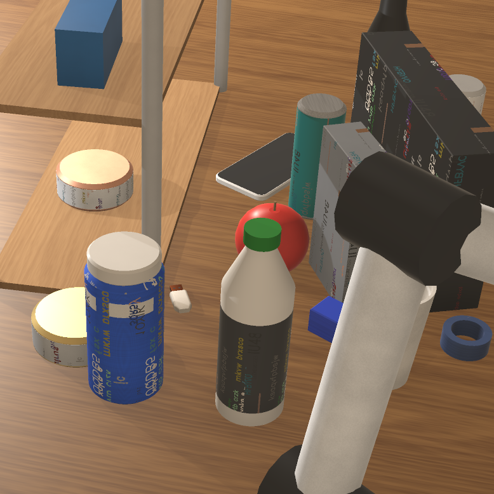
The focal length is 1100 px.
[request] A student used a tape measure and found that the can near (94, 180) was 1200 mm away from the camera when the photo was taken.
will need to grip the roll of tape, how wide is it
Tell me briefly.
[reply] 46 mm
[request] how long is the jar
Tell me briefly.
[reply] 154 mm end to end.
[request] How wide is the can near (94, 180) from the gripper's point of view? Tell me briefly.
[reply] 83 mm
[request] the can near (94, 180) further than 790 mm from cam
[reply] yes
